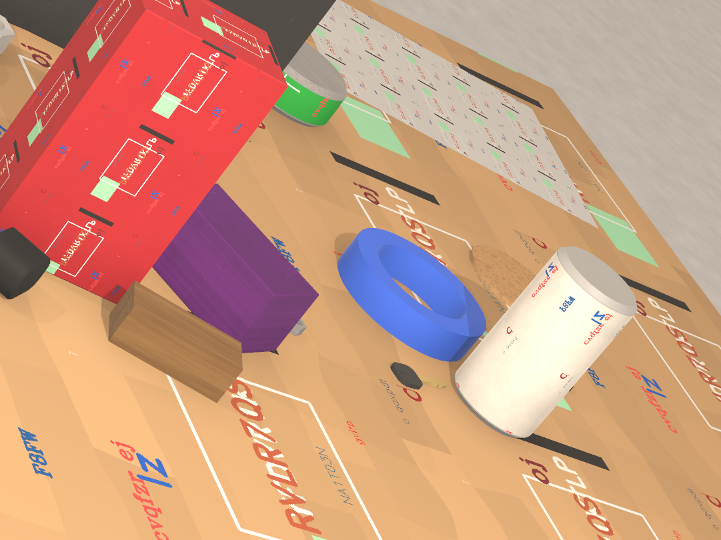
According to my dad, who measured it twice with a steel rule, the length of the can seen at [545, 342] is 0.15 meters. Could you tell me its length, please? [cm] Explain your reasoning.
Actual span = 15.0 cm (from the question)
Answer: 15.0 cm
